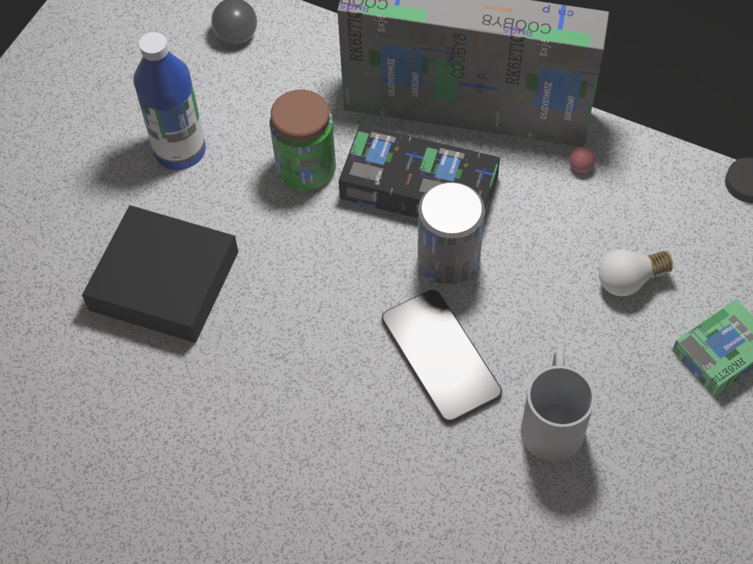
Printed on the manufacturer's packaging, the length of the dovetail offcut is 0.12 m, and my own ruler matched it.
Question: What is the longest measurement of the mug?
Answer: about 0.11 m

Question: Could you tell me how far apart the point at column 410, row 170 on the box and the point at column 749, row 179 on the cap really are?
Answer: about 0.41 m

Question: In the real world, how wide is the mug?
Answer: about 0.07 m

